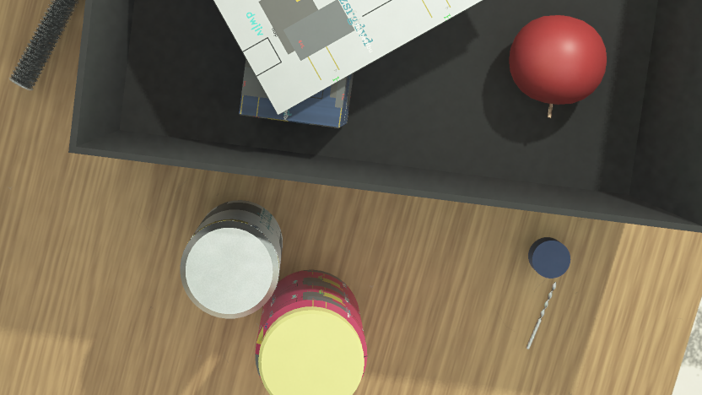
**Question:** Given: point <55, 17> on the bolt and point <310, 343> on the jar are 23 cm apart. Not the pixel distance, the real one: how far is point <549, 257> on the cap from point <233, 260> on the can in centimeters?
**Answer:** 19 cm

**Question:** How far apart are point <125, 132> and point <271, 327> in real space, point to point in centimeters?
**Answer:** 15.1 cm

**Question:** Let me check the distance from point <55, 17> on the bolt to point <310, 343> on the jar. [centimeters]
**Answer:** 23 cm

